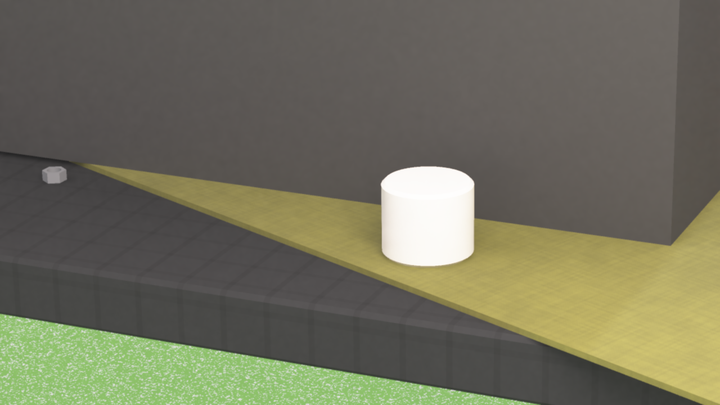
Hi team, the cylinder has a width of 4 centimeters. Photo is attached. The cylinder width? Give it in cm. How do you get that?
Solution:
Physical size = 4.0 cm (as stated)
So the width is 4.0 cm.
